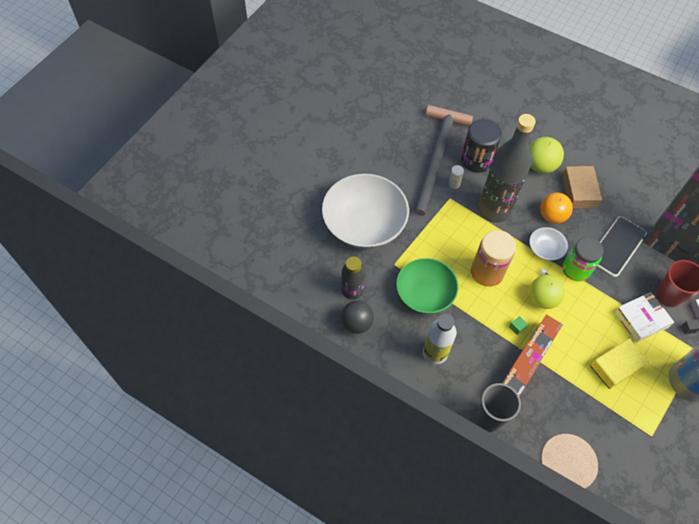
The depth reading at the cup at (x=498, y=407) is 4.3 feet.
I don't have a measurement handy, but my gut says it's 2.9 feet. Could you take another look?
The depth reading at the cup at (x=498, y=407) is 4.3 feet.
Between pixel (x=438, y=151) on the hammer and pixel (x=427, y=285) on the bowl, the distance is 1.1 feet.
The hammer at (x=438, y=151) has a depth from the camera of 5.3 feet.
